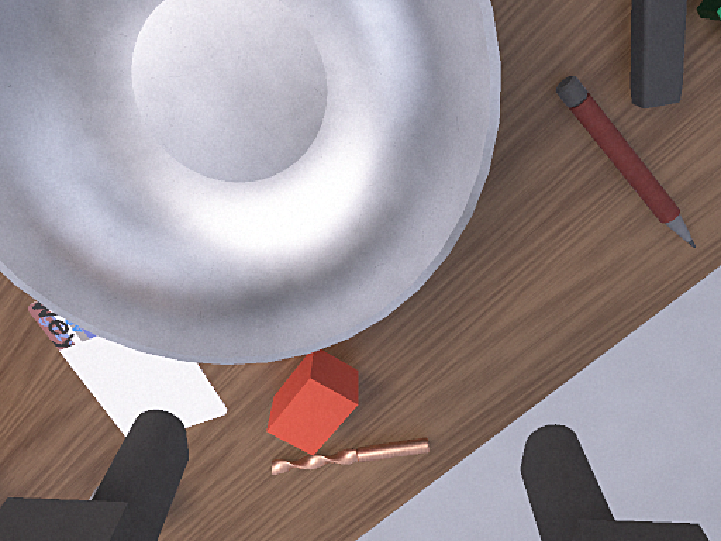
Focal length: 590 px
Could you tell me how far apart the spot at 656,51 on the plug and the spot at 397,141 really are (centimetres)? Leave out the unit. 9.1
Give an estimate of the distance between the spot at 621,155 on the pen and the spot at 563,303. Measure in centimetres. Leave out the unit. 6.9
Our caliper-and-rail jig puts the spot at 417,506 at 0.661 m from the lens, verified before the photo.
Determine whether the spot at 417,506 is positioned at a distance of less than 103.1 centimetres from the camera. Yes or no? yes
